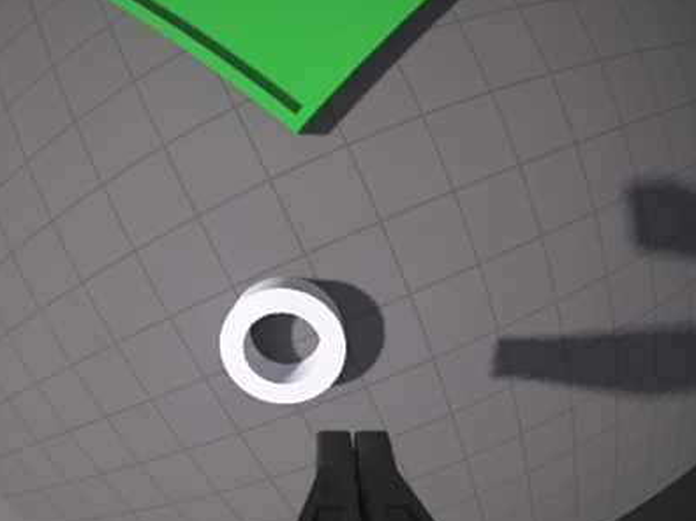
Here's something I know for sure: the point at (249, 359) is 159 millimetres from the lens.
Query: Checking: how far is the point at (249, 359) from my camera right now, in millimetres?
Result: 159 millimetres.
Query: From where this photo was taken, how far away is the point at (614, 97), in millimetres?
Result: 161 millimetres.
